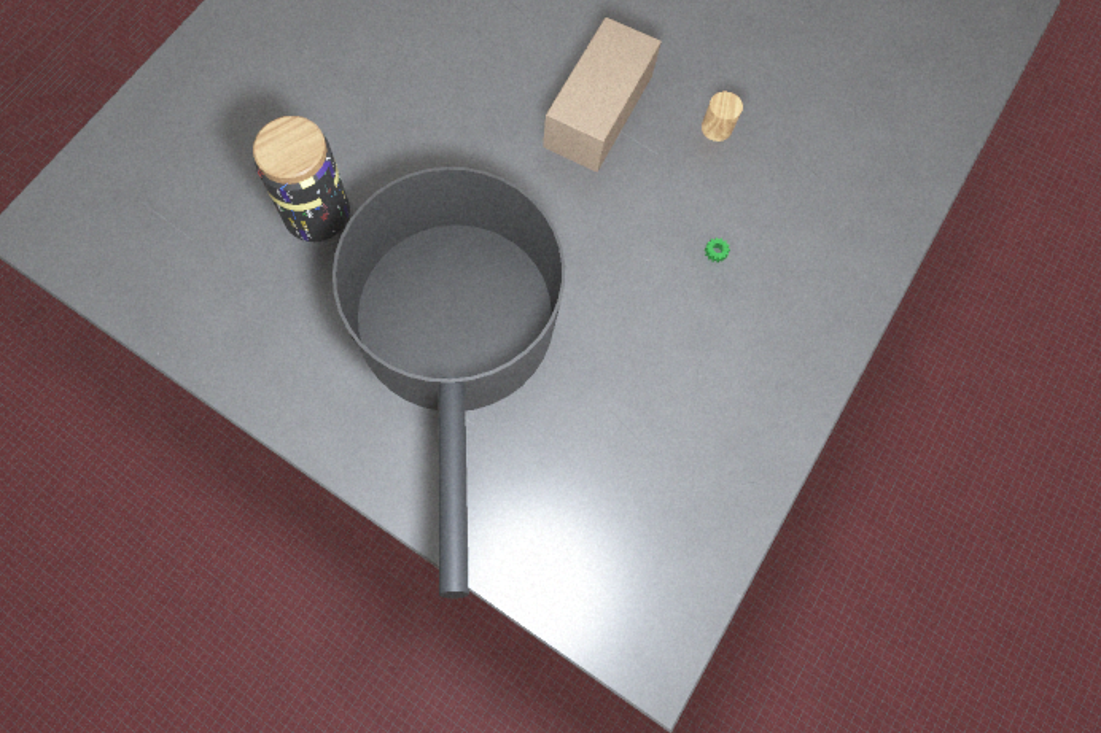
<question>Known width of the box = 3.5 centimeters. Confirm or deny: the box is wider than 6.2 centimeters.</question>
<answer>no</answer>
